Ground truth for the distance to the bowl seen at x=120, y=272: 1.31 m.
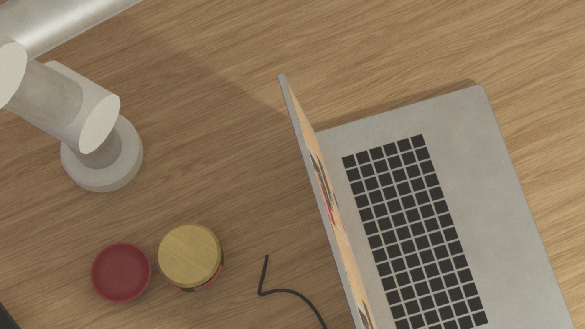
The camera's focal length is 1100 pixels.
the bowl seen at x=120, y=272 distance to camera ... 1.31 m
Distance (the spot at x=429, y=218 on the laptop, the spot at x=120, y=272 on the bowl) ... 0.37 m
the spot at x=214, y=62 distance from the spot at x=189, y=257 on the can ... 0.26 m
